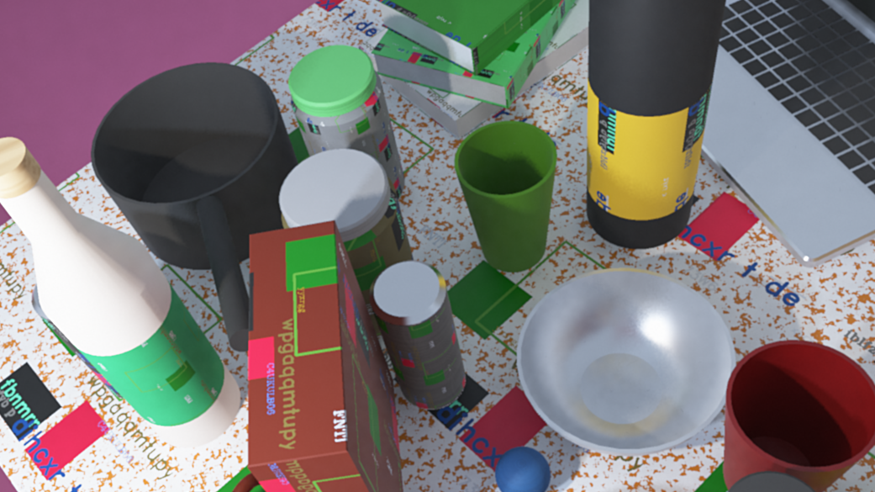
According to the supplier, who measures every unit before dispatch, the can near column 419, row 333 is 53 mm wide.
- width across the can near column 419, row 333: 53 mm.
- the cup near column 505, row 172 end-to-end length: 127 mm.
